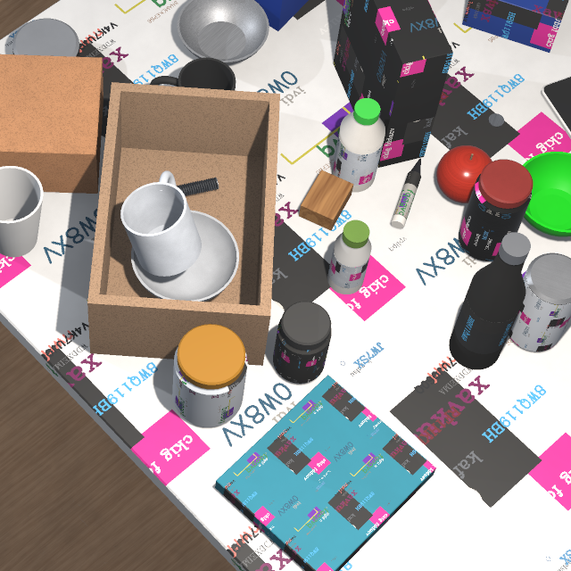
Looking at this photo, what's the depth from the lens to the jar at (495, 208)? approx. 1.79 m
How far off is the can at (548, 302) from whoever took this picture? approx. 1.73 m
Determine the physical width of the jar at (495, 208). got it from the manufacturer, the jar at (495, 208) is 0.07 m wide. 0.07 m
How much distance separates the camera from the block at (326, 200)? approx. 2.08 m
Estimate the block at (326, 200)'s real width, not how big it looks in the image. approx. 0.05 m
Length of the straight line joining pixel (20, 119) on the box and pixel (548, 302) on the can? approx. 0.71 m
